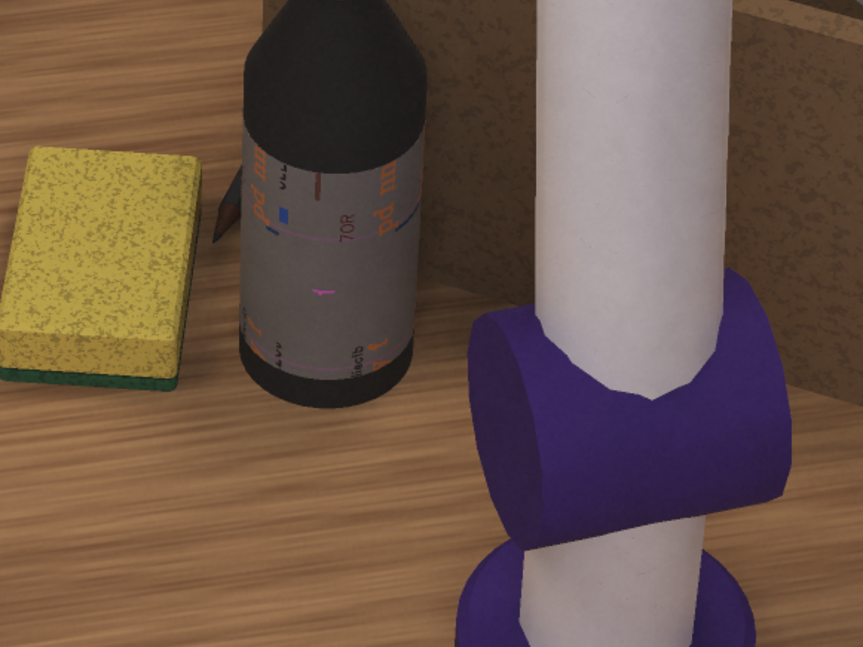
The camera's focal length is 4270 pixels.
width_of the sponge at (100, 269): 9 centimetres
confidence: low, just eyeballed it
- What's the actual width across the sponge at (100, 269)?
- Around 7 centimetres.
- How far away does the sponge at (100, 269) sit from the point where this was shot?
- Around 160 centimetres.
